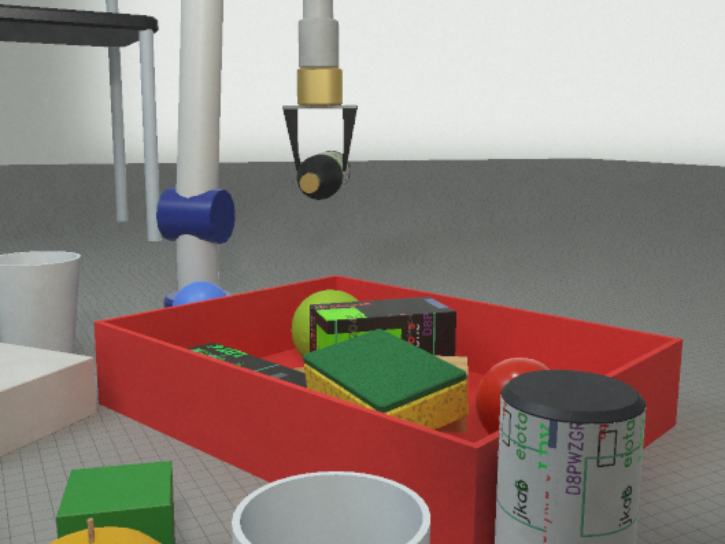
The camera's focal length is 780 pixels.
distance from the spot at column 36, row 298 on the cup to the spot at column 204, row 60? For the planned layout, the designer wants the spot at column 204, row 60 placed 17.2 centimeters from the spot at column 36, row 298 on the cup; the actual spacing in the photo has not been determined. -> 34.5 centimeters
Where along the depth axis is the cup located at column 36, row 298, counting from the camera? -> 75.8 centimeters
